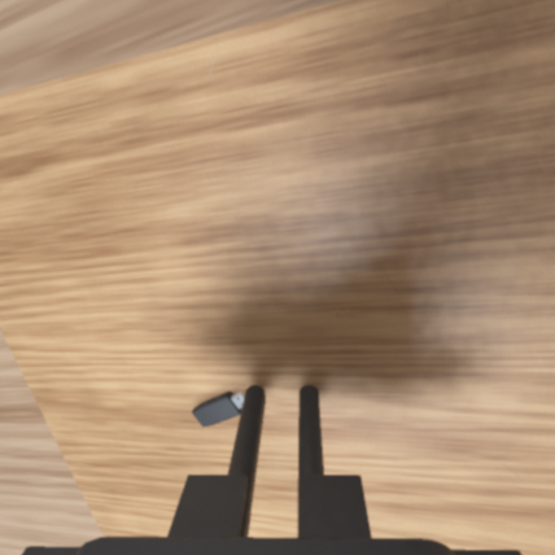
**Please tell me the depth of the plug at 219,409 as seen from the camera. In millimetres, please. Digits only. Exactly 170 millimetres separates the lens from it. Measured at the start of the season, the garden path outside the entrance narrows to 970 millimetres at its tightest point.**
170

